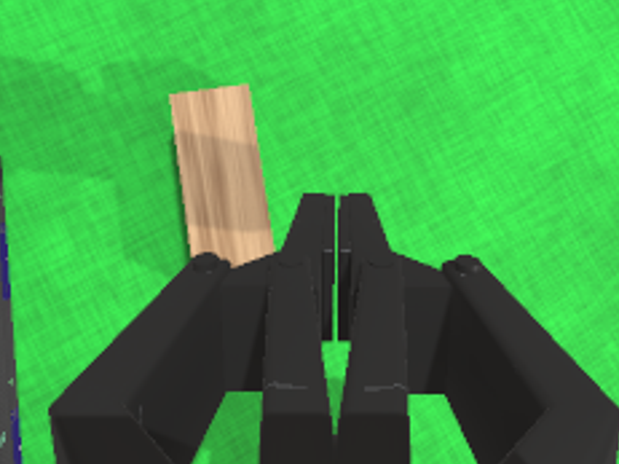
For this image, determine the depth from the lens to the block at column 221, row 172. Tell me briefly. Estimated at 14.8 cm.
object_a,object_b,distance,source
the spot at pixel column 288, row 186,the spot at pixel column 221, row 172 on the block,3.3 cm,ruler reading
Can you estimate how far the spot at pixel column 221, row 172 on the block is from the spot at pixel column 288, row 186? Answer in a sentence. It comes to 3.3 cm.
